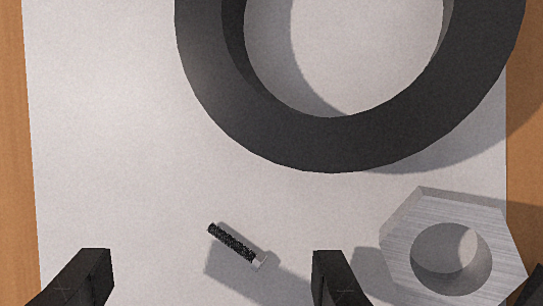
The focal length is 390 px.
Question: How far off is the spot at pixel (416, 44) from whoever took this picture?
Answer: 5.8 in.

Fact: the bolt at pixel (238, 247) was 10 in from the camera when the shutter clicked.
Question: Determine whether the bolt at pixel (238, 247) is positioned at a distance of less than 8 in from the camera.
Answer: No.

